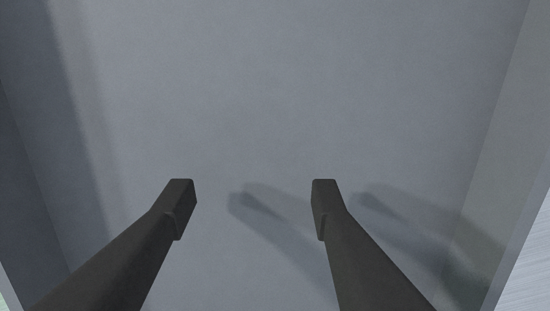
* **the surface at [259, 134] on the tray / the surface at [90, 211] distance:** 10.3 cm
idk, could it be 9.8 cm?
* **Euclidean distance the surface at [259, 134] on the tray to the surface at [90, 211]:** 10.3 cm
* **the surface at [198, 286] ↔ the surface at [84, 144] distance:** 10.3 cm
